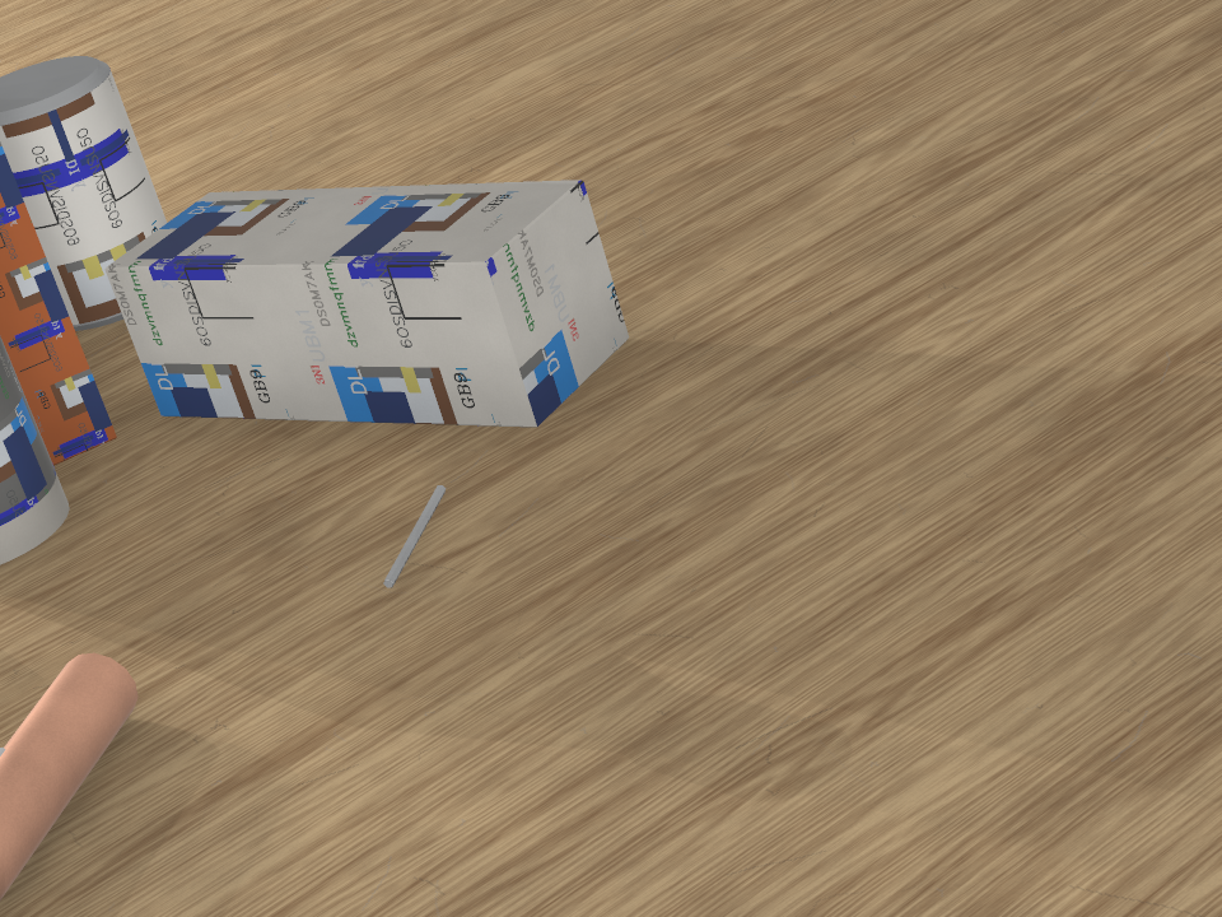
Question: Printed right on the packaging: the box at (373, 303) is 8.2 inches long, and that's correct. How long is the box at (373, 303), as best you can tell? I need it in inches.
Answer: 8.2

